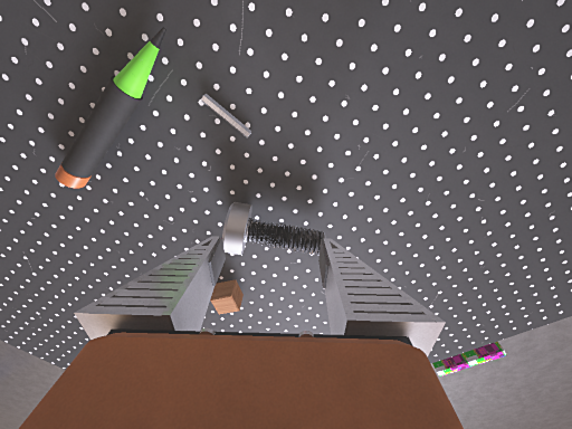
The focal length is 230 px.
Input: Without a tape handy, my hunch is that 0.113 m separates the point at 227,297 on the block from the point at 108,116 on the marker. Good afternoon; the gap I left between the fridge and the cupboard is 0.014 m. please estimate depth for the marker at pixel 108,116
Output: 0.139 m
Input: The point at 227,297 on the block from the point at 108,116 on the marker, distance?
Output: 0.159 m
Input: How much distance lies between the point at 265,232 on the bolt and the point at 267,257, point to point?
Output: 0.049 m
